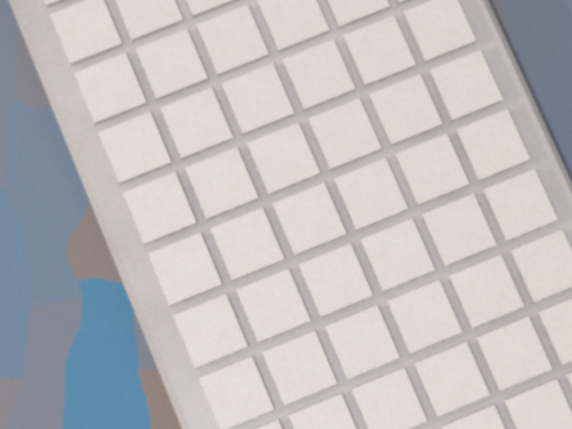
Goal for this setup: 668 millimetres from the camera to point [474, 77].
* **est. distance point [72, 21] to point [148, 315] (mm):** 88
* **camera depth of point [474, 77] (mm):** 489
